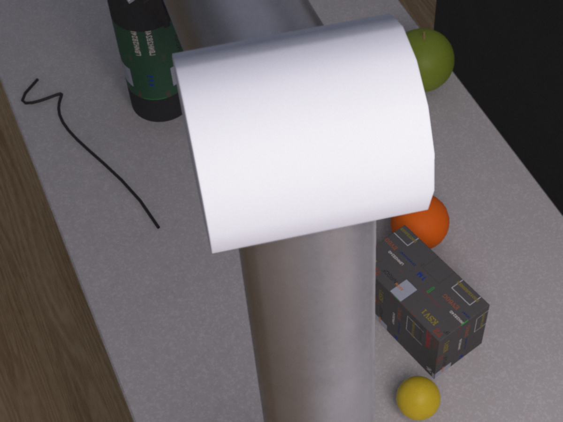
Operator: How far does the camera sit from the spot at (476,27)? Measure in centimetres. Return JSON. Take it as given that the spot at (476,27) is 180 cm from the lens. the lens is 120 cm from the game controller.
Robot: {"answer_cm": 180}
